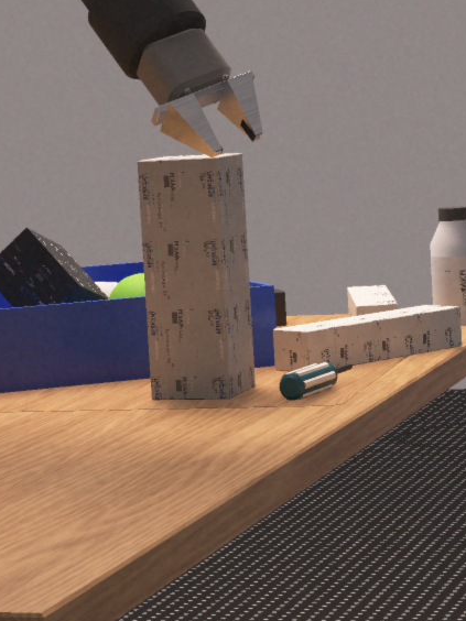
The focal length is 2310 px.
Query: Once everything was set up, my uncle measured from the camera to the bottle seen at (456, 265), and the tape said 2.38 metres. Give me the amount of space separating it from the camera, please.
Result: 2.38 metres
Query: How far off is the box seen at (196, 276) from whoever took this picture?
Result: ~1.94 metres
